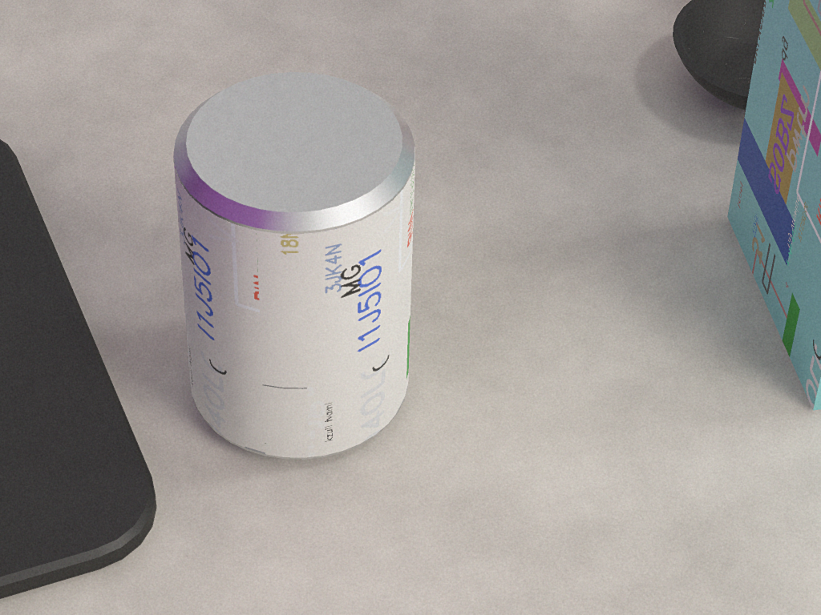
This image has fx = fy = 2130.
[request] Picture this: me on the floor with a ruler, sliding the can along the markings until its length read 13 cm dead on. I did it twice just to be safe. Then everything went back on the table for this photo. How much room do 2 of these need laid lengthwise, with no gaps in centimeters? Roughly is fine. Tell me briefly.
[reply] That comes to 26 cm.
